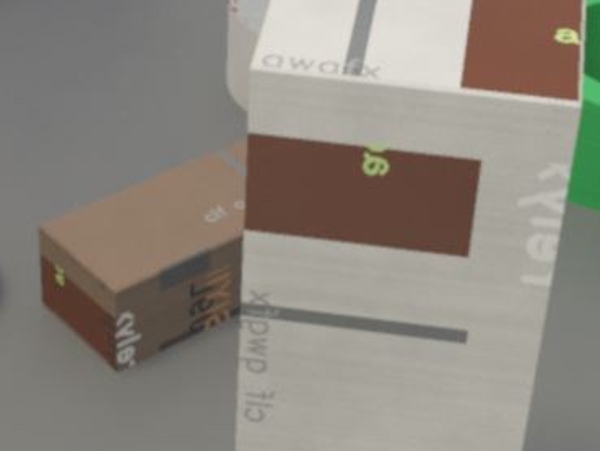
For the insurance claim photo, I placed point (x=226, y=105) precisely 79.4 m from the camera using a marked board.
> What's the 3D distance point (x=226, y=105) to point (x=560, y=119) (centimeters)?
40.3 centimetres
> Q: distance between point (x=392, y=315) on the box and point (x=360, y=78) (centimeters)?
6.5 centimetres
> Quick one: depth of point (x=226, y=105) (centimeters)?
79.4 m can't be right. It looks like about 79.4 centimetres.
